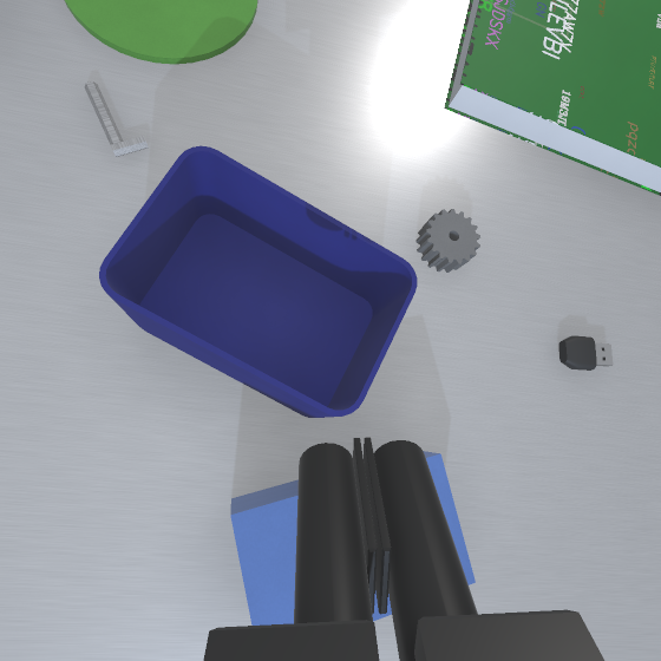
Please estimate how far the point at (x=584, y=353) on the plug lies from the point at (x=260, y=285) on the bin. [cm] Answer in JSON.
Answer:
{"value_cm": 17.4}
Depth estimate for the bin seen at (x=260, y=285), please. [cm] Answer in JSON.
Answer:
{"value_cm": 21.3}
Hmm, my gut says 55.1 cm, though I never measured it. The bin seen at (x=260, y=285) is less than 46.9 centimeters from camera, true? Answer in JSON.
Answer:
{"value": true}
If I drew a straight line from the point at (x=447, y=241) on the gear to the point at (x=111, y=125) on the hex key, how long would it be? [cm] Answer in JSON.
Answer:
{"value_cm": 17.3}
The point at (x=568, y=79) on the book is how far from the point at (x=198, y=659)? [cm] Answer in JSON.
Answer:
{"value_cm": 34.7}
